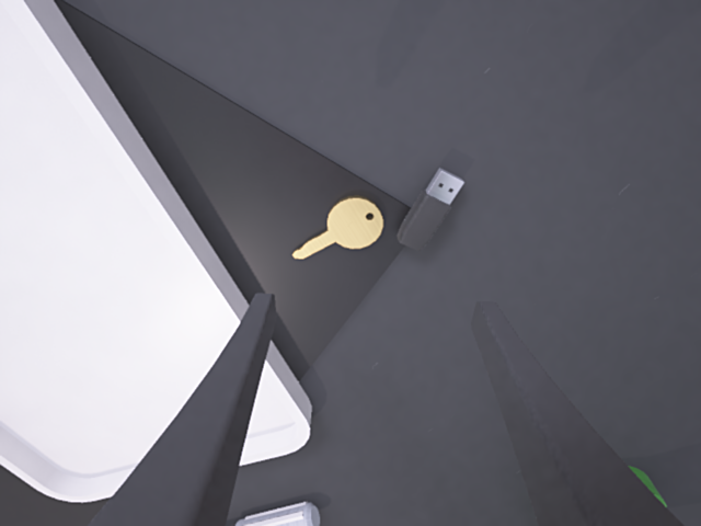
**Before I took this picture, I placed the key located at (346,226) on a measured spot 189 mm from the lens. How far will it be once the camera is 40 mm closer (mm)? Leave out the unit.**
149

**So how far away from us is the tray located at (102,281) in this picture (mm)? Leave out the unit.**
205

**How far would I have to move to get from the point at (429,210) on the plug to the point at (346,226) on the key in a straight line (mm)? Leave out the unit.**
39

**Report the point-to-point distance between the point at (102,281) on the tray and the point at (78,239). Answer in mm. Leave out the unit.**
25

